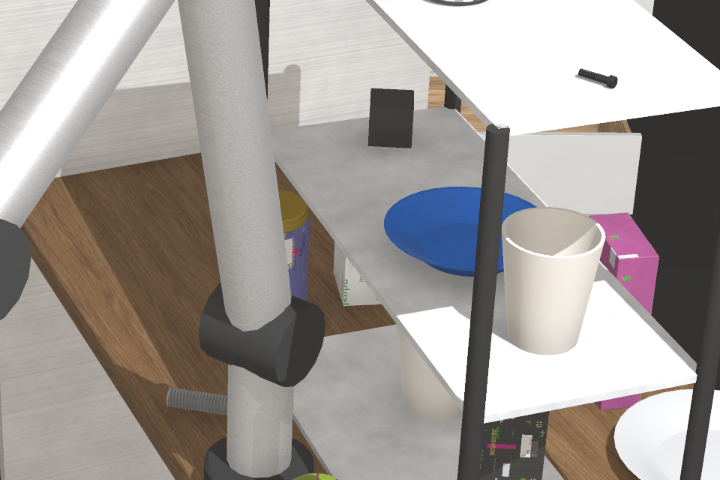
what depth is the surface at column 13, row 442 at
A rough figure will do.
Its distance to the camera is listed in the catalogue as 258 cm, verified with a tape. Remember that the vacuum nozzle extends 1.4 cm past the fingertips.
The depth of the surface at column 13, row 442 is 258 cm.
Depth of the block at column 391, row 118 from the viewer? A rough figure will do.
The depth of the block at column 391, row 118 is 196 cm.
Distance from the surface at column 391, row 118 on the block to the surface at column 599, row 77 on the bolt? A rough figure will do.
Between the surface at column 599, row 77 on the bolt and the surface at column 391, row 118 on the block, the distance is 45 cm.
